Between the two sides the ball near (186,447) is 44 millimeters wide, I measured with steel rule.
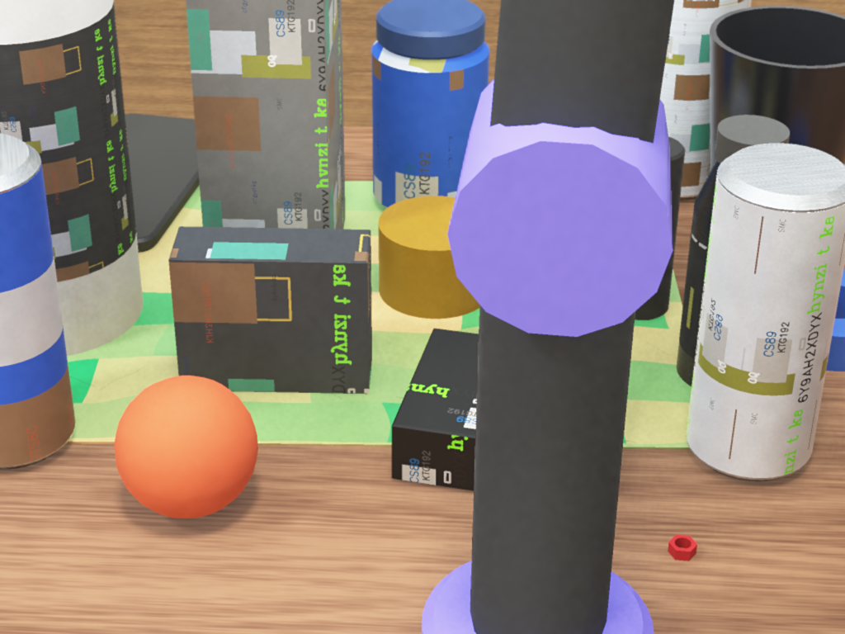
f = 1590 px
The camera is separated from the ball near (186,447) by 480 millimeters.
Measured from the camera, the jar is 640 millimeters away.
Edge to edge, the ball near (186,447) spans 44 millimeters.
